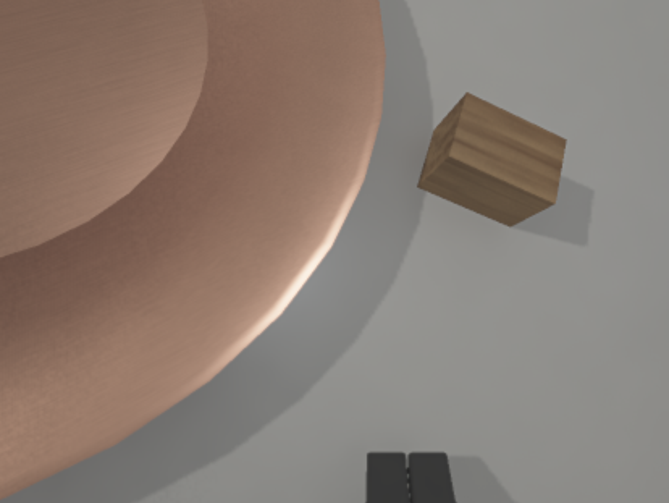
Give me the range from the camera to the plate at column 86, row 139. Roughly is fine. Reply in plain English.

Its depth is about 14 cm.

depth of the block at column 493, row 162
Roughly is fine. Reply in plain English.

Roughly 14 cm.

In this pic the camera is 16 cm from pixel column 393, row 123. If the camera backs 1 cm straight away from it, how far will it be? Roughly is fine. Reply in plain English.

That comes to 17 cm.

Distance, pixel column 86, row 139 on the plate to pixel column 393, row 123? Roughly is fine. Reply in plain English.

It comes to 9 cm.

